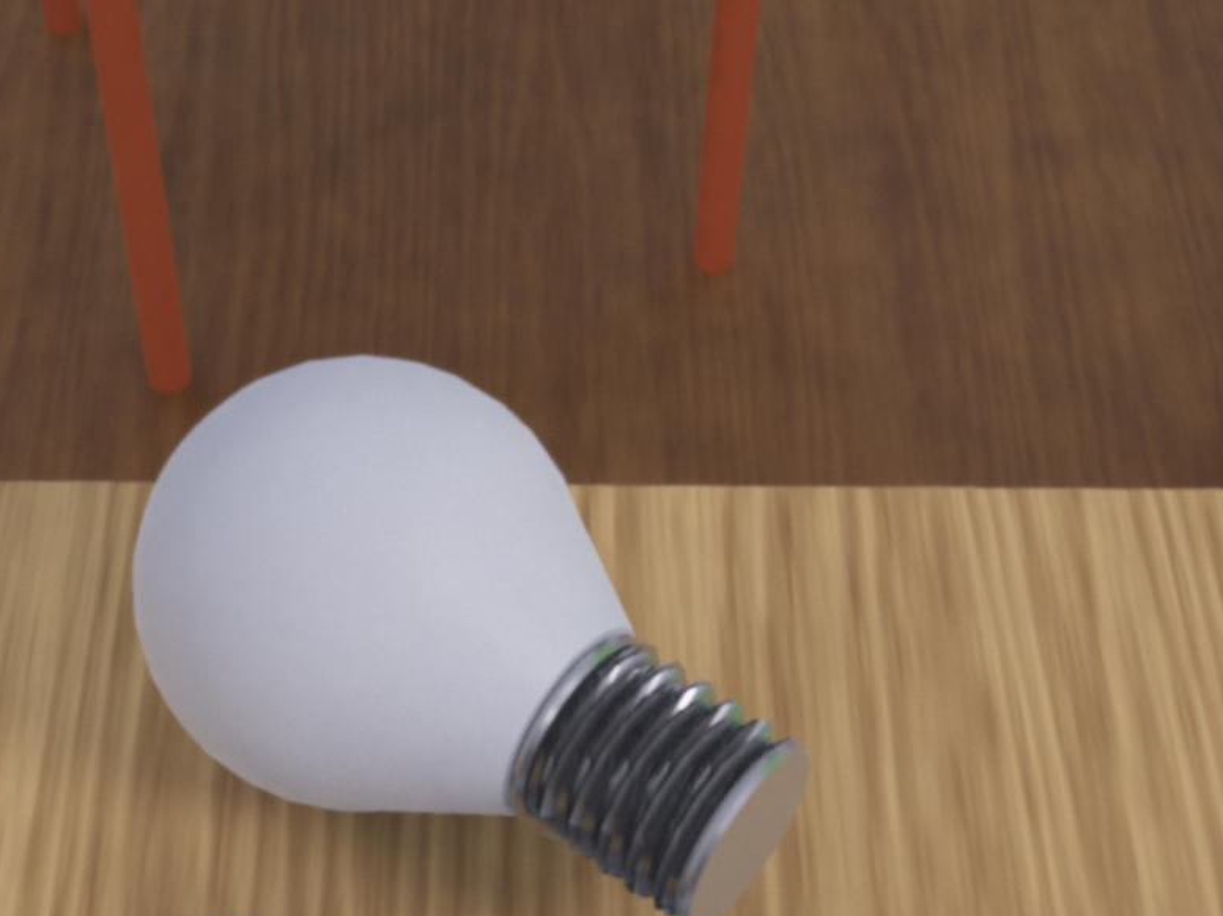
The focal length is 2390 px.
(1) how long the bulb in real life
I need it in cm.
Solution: 7.4cm
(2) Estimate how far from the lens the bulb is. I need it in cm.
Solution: 26.9cm
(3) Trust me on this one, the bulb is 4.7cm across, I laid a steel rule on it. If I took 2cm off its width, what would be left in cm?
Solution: 2.7cm
